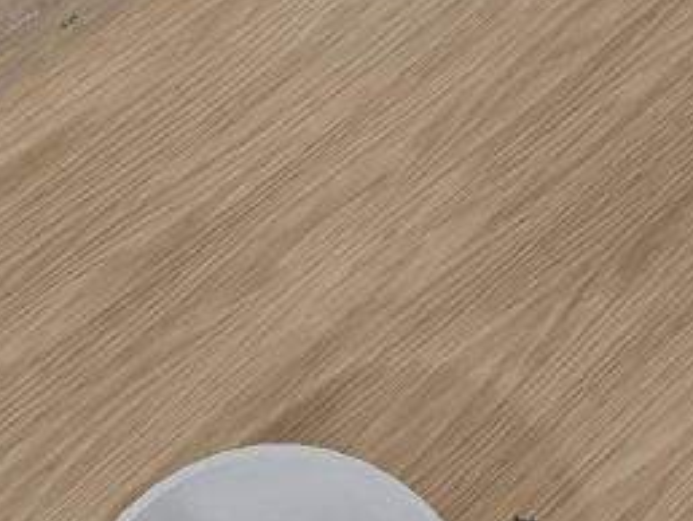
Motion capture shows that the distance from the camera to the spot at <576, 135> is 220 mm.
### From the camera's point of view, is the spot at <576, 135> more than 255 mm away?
nope

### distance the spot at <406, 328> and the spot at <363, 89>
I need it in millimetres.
79 mm

